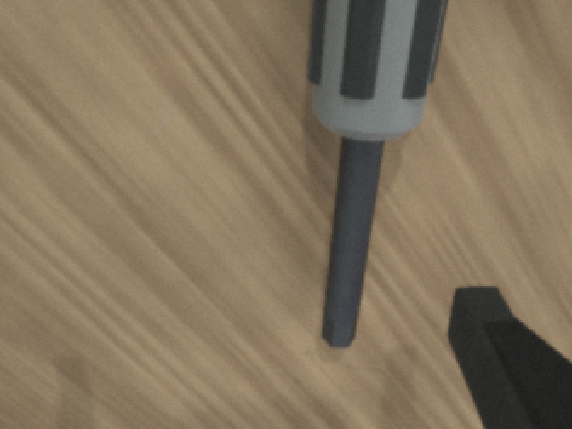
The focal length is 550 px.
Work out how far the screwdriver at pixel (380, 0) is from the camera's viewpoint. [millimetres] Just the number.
97
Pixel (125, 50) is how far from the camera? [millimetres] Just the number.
125
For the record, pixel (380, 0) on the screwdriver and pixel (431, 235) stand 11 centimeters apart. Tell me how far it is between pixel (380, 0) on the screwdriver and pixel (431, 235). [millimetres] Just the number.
110
